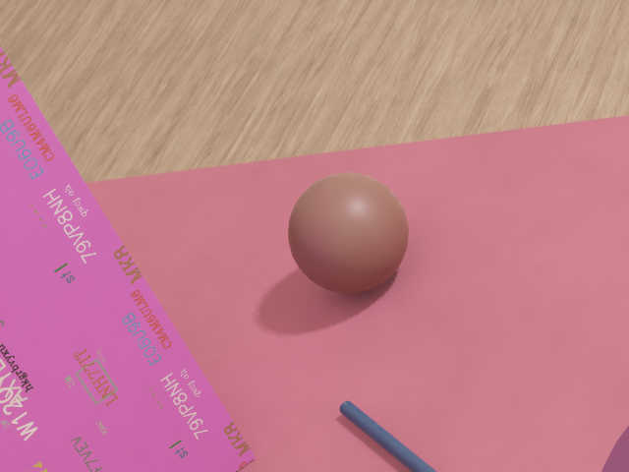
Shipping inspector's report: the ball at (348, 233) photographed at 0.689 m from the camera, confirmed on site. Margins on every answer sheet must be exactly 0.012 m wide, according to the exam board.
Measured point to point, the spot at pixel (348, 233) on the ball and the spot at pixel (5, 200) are 0.136 m apart.
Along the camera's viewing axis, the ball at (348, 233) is 0.689 m out.
